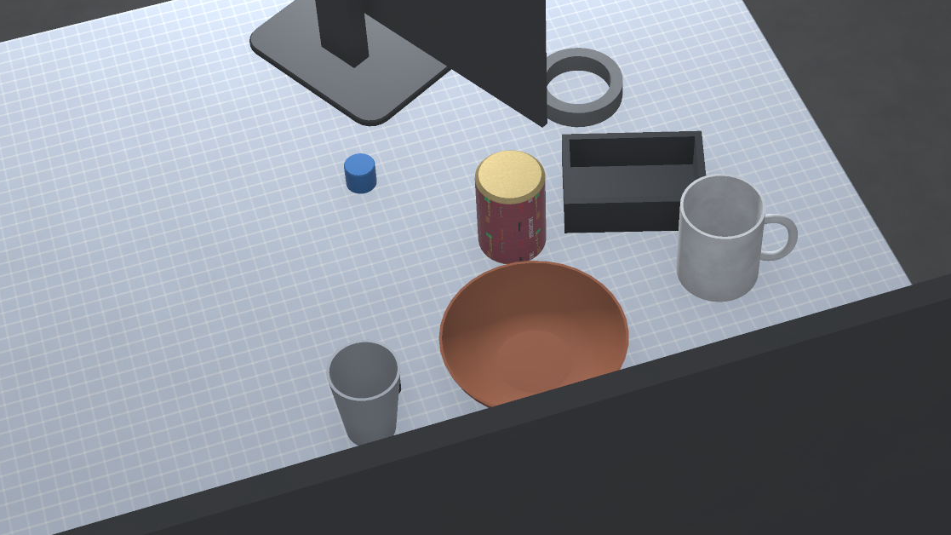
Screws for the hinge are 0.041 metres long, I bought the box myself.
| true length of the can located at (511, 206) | 0.12 metres |
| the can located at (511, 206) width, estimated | 0.07 metres |
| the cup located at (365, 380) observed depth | 1.99 metres |
